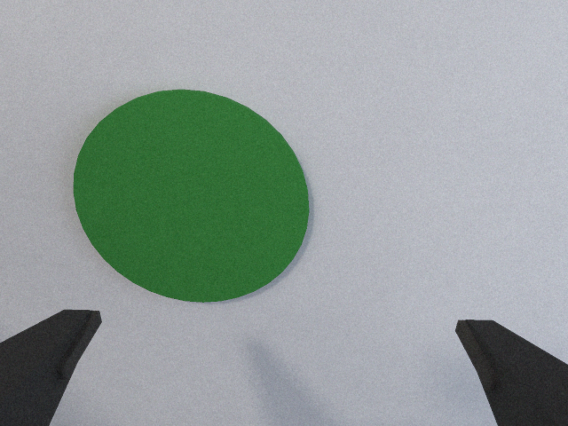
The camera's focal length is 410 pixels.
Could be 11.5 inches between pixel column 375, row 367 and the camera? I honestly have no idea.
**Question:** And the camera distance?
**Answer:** 8.6 inches

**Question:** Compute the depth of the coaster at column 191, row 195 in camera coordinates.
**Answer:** 6.6 inches

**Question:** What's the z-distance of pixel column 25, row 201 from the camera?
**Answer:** 6.8 inches

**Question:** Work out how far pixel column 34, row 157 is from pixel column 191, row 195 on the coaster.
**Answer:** 2.5 inches

